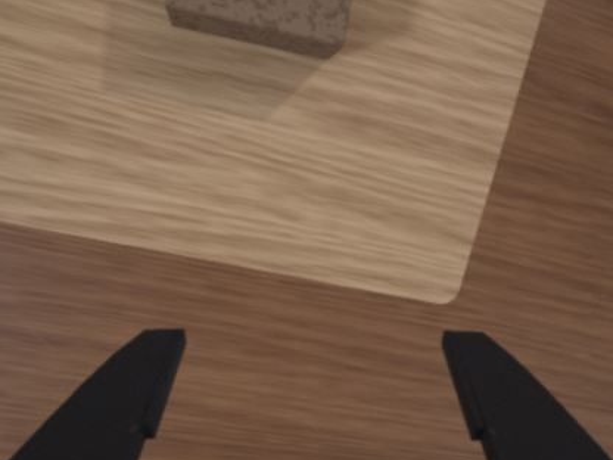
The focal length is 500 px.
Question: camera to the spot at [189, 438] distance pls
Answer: About 11 inches from the camera.

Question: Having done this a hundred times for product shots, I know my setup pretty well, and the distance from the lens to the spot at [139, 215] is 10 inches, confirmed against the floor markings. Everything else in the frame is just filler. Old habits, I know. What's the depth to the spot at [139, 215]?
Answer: Depth: 10 inches.

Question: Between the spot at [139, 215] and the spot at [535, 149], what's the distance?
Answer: Straight line: 8.7 inches.

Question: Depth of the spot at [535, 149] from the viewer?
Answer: That's 11.3 inches.

